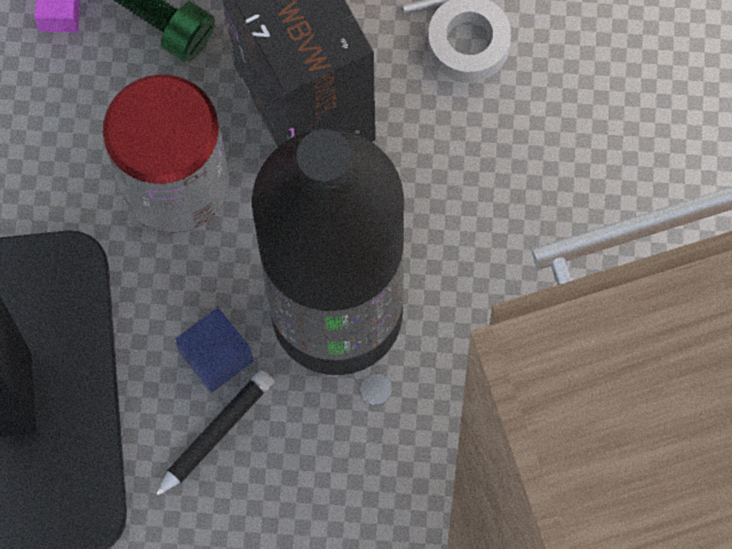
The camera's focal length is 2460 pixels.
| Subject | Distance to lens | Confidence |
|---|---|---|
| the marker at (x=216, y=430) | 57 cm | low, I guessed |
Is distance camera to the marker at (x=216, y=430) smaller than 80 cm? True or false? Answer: false
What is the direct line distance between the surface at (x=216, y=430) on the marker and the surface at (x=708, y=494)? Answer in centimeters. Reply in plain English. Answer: Roughly 58.5 cm in a straight line.
